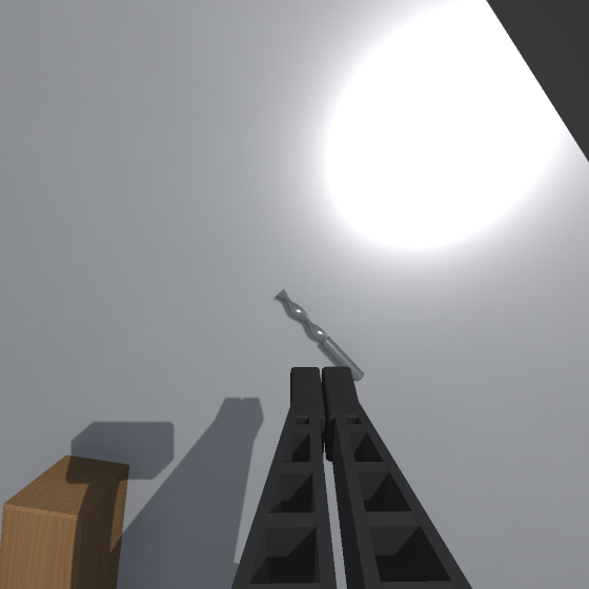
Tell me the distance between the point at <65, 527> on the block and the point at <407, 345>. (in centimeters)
Around 22.7 centimetres.

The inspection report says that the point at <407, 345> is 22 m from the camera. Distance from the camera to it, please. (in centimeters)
Roughly 21.9 centimetres. The 22 m figure must have the wrong number or unit.

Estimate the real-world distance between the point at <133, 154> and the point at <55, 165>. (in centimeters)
Roughly 5.3 centimetres in a straight line.

